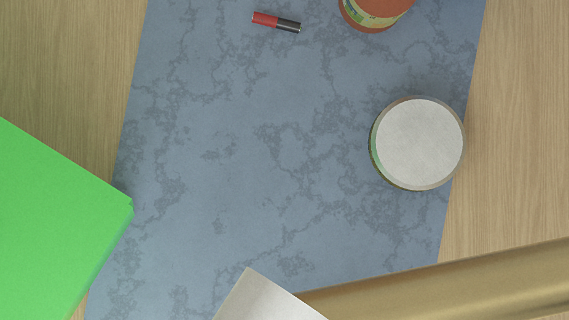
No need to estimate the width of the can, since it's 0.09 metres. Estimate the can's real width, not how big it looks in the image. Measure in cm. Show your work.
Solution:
Actual size ~ 9.0 cm (from the question)
There's nothing to calculate: the width is 9.0 cm.
